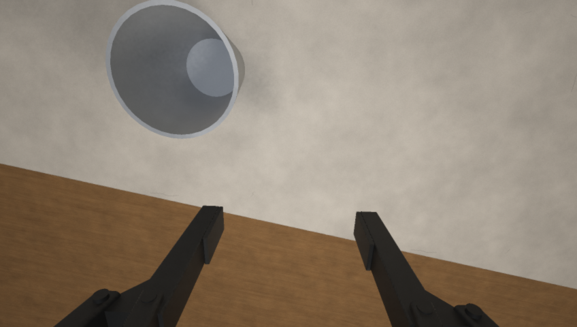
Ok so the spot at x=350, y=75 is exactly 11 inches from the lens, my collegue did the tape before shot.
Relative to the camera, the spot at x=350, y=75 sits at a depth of 11 inches.
